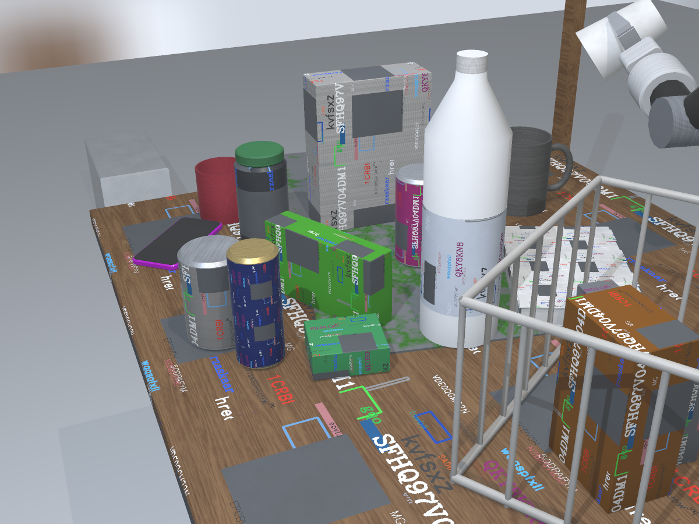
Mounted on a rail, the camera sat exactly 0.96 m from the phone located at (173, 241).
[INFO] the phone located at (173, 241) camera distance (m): 0.96
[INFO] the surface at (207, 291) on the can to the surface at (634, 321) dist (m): 0.367
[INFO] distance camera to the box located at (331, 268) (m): 0.79
